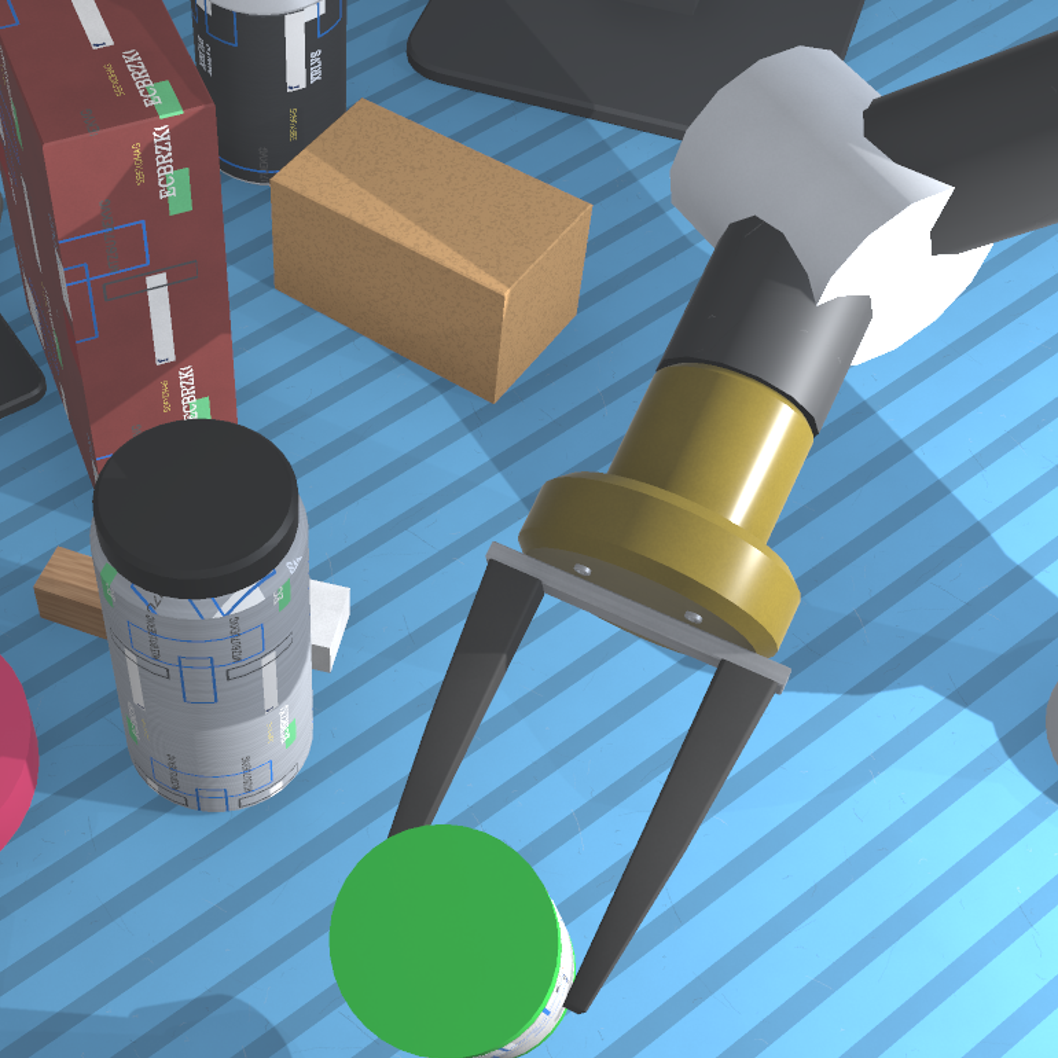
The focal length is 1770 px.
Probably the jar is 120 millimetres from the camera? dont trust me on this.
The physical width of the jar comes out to 70 millimetres.
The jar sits 569 millimetres from the camera.
